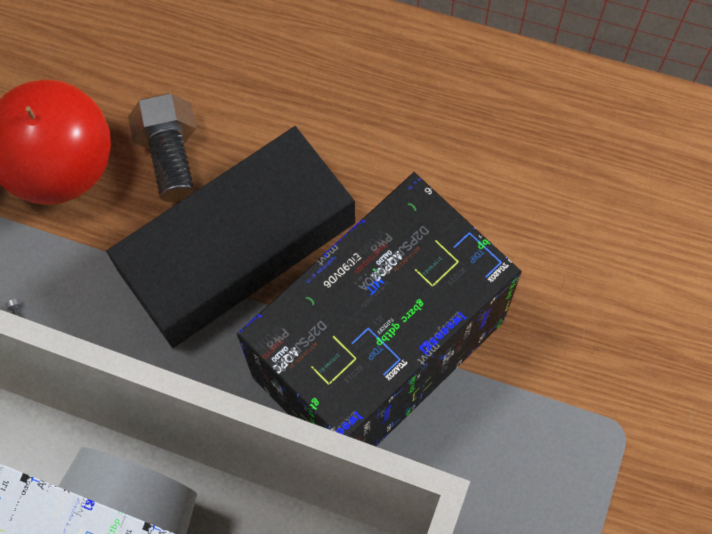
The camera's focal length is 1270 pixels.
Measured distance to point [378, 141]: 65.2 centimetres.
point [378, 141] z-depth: 65.2 centimetres
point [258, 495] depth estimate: 59 centimetres
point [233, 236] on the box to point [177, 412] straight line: 13.9 centimetres
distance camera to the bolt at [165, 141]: 62.9 centimetres
